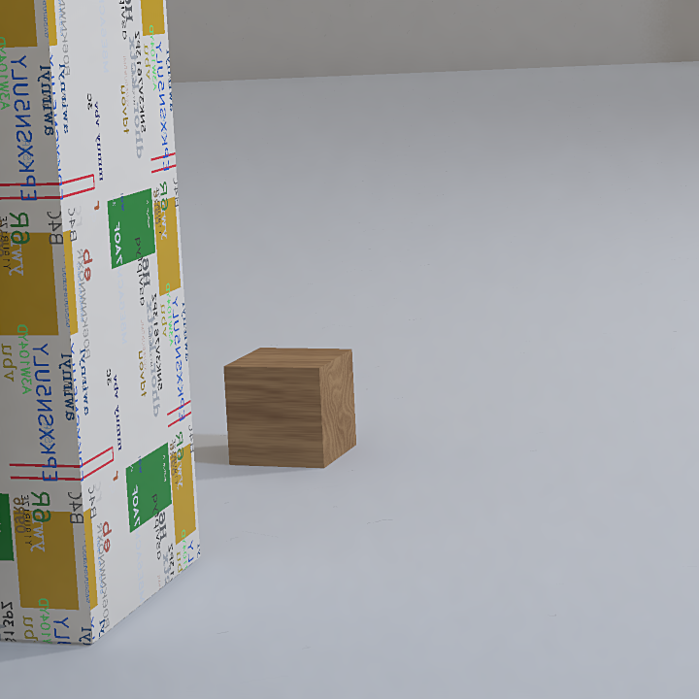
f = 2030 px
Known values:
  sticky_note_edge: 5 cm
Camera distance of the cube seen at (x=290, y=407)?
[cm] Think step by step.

Actual size ≈ 4.0 cm
Opposite edges: (226, 407), (353, 407)
Apparent size = 353 - 226 = 127 px
Distance from the camera = focal length × actual size / apparent size = 2030 × 4.0 / 127 = 63.9 cm
